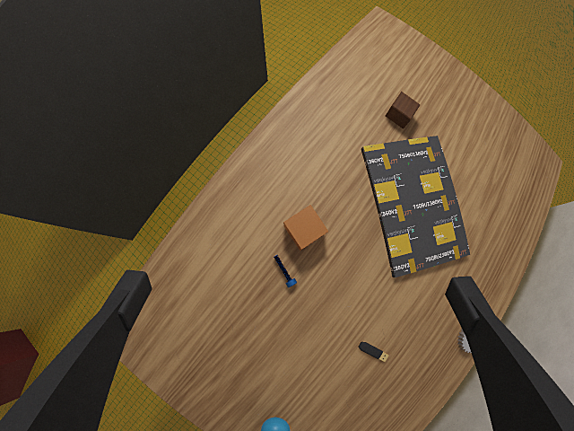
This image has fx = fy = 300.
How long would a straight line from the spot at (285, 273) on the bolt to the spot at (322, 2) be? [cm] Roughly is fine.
145
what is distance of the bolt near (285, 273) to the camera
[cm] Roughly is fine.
41
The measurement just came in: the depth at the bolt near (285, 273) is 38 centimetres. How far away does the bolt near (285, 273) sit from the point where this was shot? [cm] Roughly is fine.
38
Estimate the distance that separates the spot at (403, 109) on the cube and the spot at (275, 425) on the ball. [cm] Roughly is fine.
47
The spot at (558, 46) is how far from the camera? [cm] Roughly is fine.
118
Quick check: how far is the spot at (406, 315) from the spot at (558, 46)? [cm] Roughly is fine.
226
